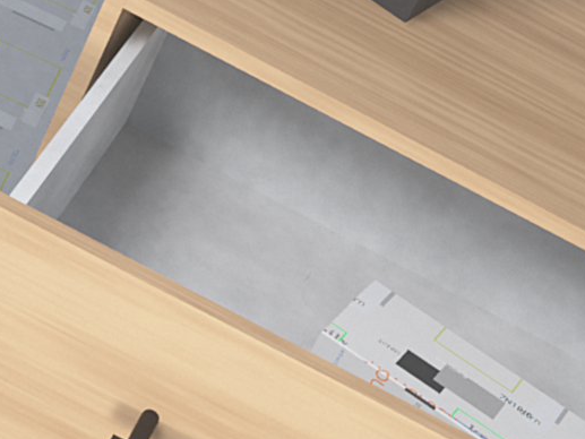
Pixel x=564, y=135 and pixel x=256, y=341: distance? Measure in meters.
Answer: 0.294 m
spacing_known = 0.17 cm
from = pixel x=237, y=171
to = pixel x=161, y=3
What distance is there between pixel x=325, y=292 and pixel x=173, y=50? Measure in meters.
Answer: 0.154 m
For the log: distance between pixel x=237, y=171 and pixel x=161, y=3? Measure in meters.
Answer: That 0.17 cm doesn't fit this picture. I'd estimate 0.171 m.
